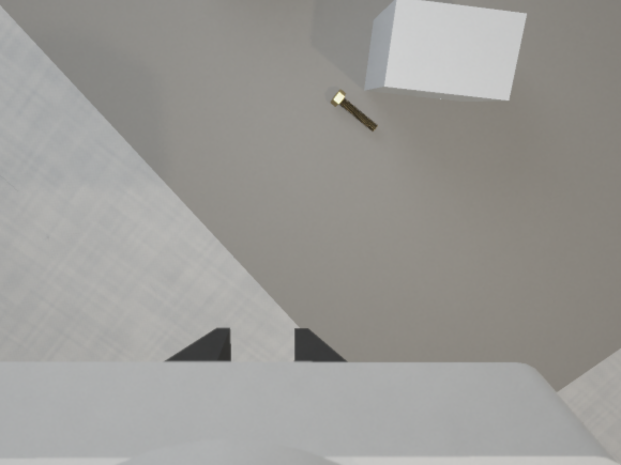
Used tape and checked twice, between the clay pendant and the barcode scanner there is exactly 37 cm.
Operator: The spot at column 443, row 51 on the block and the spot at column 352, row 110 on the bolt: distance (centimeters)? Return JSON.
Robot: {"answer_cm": 7.4}
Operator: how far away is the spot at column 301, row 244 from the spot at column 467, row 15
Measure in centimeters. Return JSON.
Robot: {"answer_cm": 17}
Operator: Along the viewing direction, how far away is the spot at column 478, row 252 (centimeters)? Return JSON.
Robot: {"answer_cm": 33.4}
